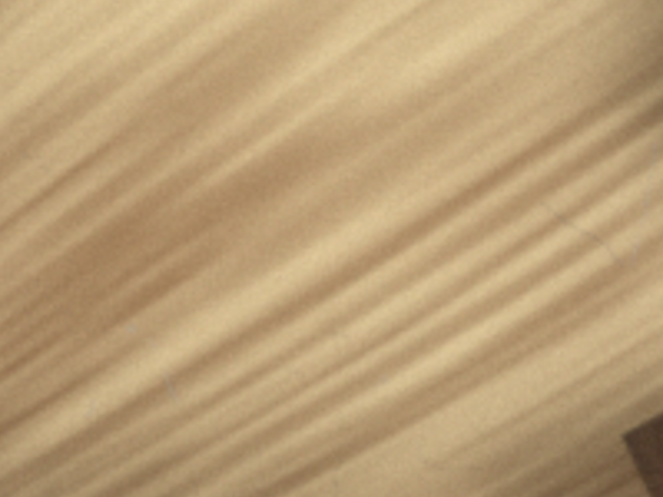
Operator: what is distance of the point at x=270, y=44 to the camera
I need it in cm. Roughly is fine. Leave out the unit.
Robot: 8
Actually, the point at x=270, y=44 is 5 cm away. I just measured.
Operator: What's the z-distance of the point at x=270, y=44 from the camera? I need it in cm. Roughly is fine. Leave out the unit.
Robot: 5
